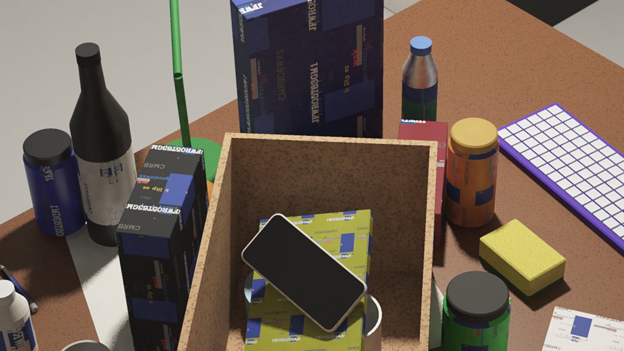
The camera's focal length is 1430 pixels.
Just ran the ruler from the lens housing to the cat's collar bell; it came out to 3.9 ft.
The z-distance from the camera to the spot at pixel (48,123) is 10.5 ft.
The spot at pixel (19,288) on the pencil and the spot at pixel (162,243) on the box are 1 ft apart.
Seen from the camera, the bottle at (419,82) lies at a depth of 6.6 ft.
